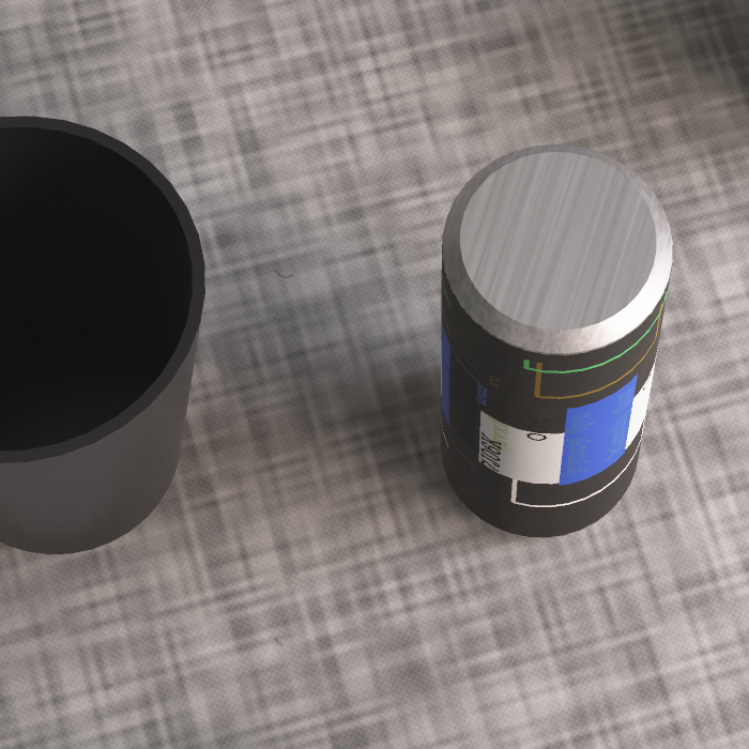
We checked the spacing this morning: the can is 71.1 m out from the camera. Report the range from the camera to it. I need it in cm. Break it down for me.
71.1 m can't be right, so I'll go by the picture.
True size ≈ 5.2 cm
Endpoints: (440, 339), (659, 343)
Apparent size = √((659 - 440)² + (343 - 339)²) = 219 px
Focal length ≈ 3010 px
Distance = focal length · true size / apparent size = 3010 · 5.2 / 219 = 71.5 cm
